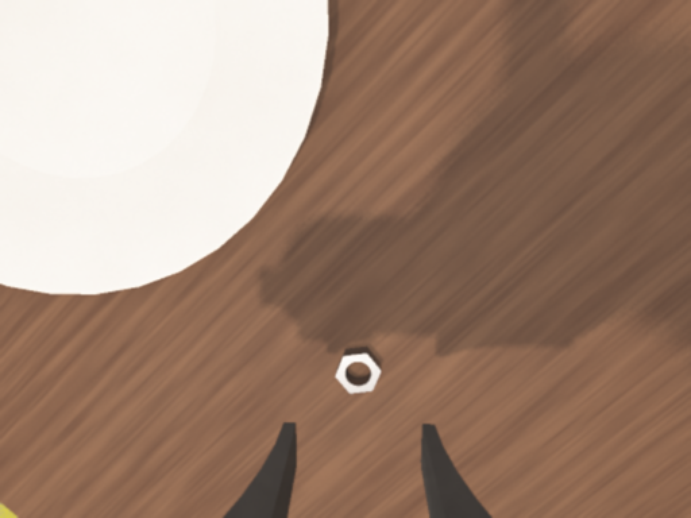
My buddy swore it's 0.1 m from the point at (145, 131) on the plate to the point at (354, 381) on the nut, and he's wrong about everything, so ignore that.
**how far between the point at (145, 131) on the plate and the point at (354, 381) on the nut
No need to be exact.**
0.13 m

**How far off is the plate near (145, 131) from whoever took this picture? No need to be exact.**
0.21 m

